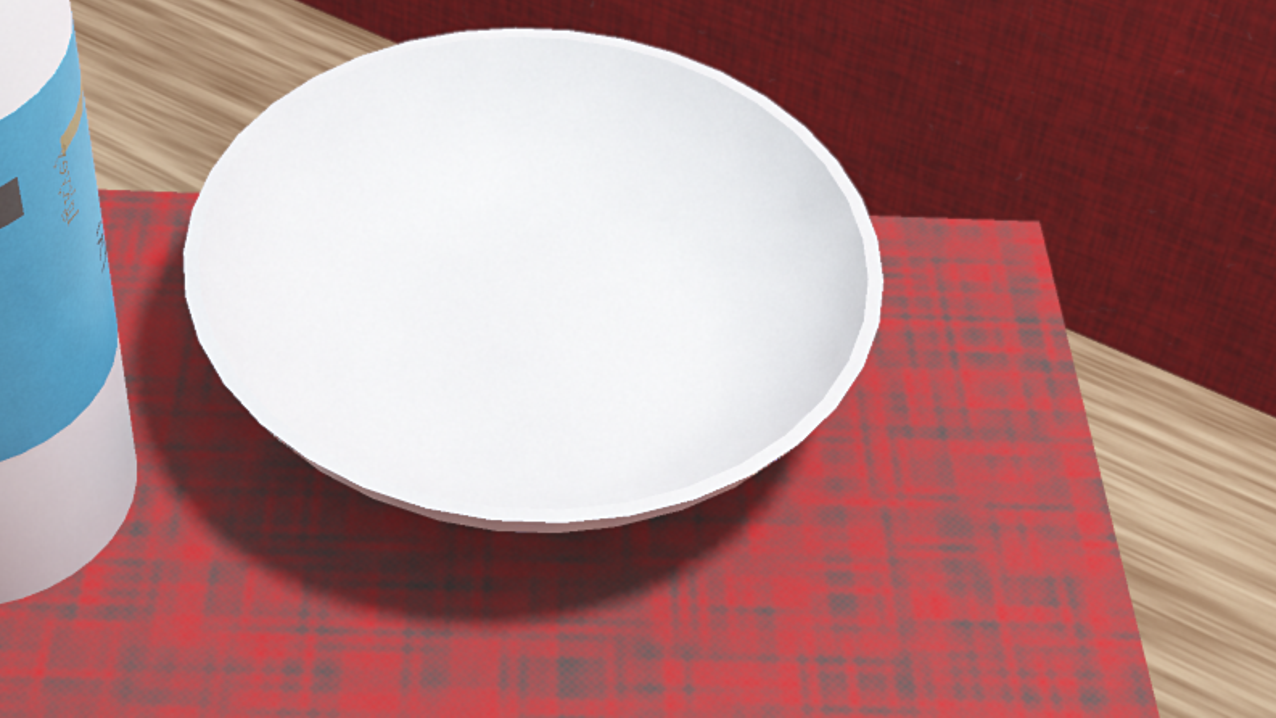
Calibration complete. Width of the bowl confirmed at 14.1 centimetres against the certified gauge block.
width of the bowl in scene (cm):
14.1
